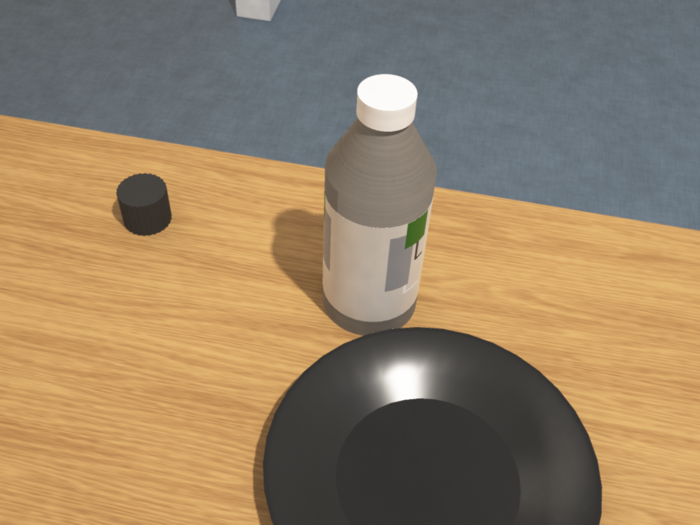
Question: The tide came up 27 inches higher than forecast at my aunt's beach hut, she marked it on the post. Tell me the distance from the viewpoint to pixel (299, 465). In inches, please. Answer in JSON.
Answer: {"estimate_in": 16.8}

